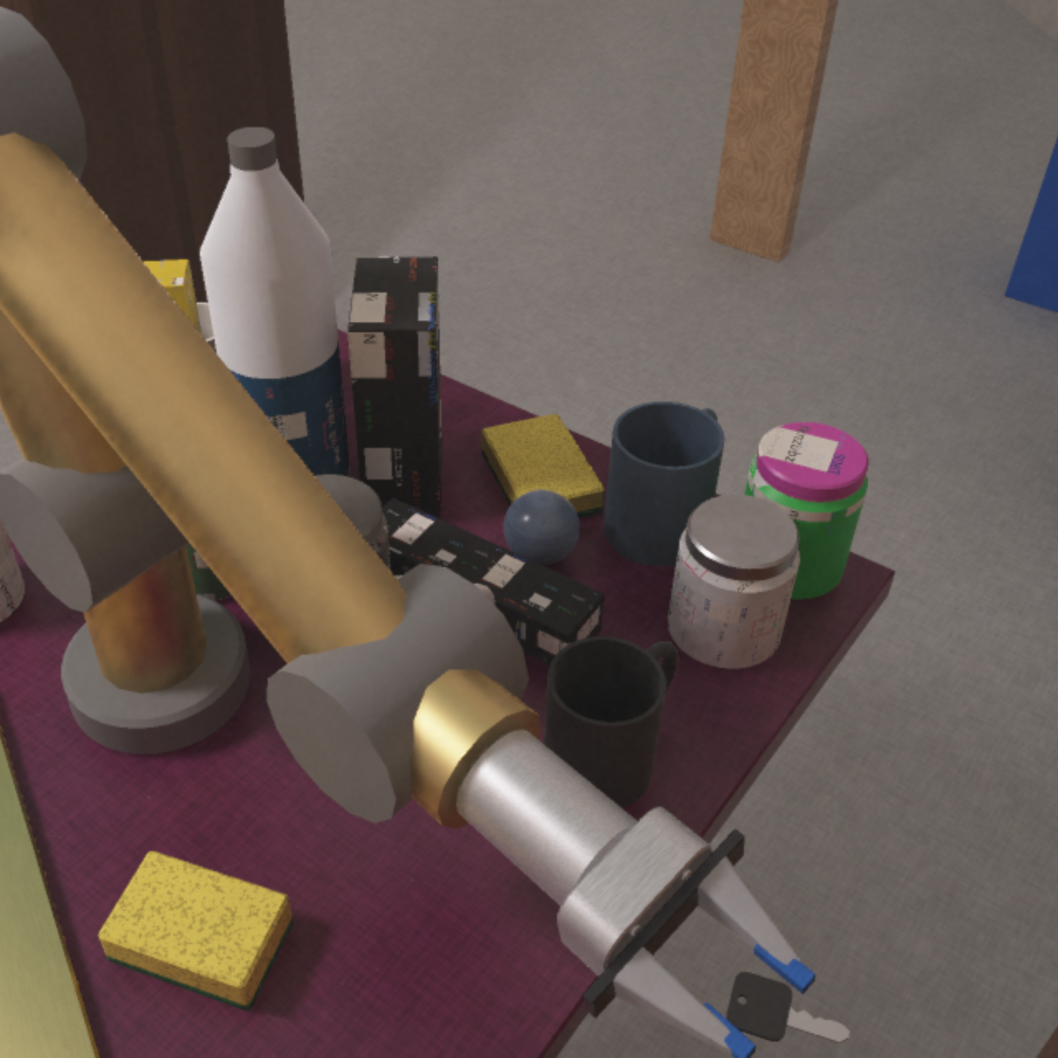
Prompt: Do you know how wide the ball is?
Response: roughly 5.4 cm

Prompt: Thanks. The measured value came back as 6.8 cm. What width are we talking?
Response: 6.8 cm

